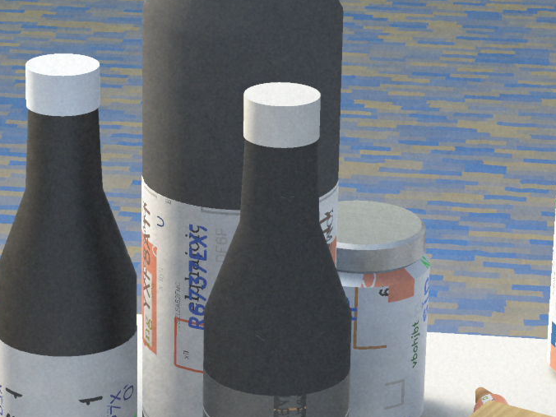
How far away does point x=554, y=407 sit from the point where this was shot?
The depth is 119.7 centimetres.
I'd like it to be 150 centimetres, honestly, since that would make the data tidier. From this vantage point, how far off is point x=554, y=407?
Point x=554, y=407 sits about 119.7 centimetres away.
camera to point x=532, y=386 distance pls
Around 122 centimetres.
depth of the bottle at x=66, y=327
Approximately 96.1 centimetres.
